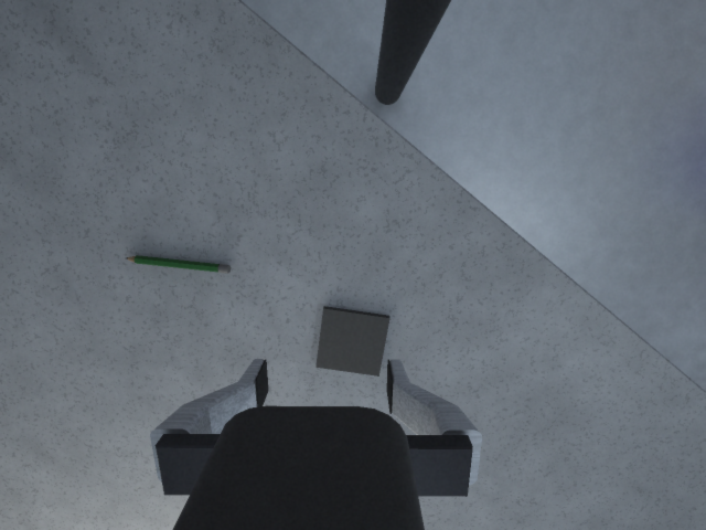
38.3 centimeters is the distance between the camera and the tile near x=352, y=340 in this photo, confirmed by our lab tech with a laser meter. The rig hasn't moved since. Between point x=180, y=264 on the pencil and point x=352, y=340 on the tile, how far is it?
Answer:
19.3 centimeters
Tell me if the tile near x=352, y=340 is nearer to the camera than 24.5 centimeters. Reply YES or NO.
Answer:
NO
